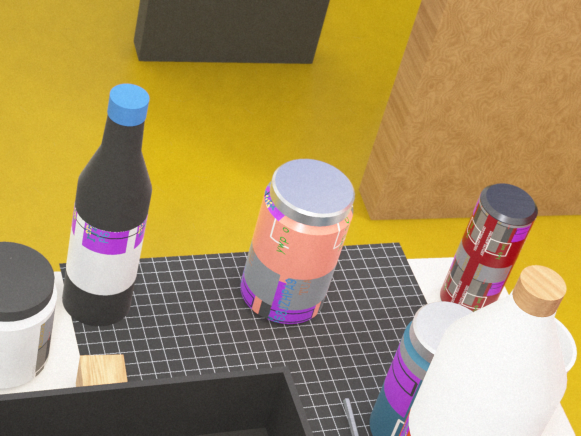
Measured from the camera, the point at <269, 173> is 264.8 centimetres away.
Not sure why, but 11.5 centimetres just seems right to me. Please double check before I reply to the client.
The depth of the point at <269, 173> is 264.8 centimetres.
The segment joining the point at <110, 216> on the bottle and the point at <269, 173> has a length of 161.4 centimetres.
